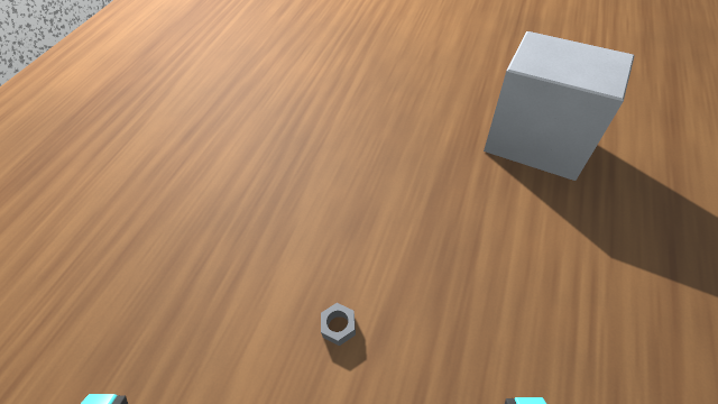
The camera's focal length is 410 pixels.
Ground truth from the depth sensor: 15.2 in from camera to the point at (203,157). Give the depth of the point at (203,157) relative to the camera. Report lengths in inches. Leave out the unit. 15.2
